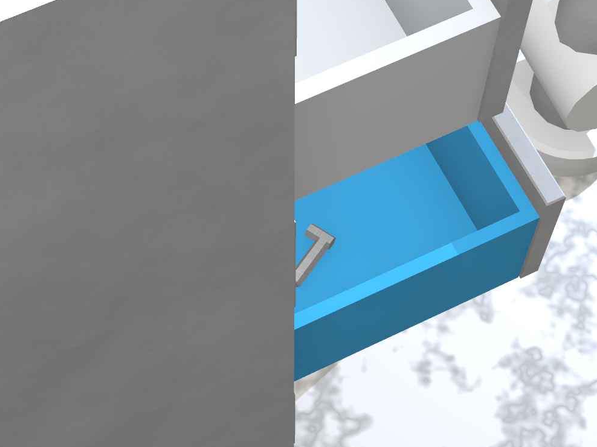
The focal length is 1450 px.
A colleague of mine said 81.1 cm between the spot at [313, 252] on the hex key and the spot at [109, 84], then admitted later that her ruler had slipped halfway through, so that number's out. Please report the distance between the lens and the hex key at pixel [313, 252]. approx. 86.3 cm
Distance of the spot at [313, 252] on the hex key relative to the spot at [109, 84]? approx. 44 cm
